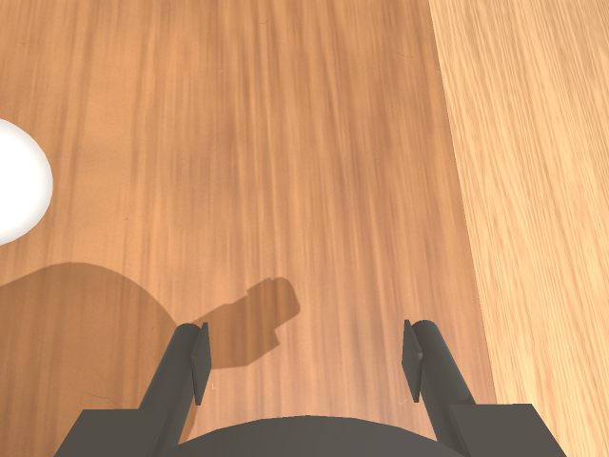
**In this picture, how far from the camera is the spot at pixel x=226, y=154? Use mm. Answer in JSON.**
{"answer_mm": 241}

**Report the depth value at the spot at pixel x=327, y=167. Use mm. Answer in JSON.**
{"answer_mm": 252}

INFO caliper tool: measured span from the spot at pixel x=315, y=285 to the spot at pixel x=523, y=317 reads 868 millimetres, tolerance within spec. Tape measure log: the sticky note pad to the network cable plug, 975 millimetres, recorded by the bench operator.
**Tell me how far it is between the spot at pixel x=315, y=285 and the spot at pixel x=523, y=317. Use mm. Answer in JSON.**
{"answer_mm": 868}

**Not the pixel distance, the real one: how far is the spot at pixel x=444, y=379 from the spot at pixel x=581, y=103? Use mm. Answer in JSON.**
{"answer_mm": 1298}

